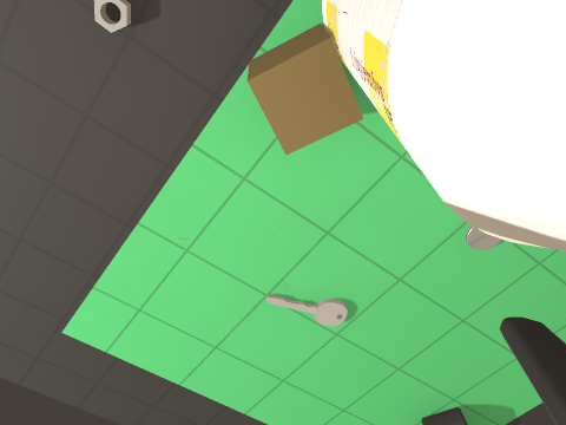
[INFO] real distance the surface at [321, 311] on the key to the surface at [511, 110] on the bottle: 21.8 cm
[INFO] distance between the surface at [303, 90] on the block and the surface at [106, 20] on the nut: 8.7 cm
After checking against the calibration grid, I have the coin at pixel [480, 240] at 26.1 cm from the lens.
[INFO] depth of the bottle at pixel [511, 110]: 6.3 cm
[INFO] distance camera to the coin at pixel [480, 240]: 26.1 cm
